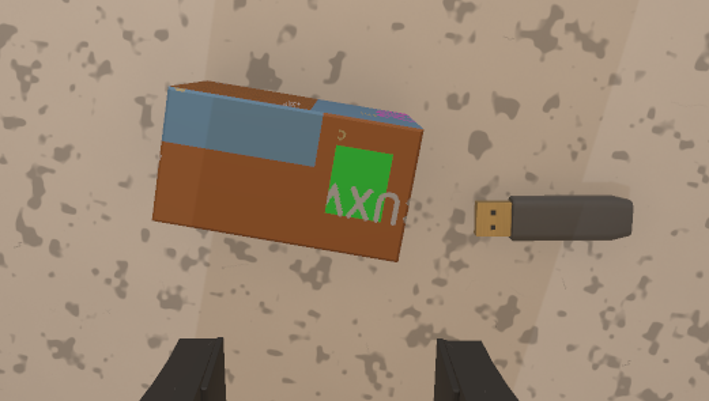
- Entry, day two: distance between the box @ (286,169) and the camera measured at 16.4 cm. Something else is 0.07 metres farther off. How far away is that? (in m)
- 0.234 metres
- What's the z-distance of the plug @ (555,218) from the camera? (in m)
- 0.209 metres
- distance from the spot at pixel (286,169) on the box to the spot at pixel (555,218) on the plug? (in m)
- 0.089 metres
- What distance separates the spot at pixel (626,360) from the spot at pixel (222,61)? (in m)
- 0.159 metres
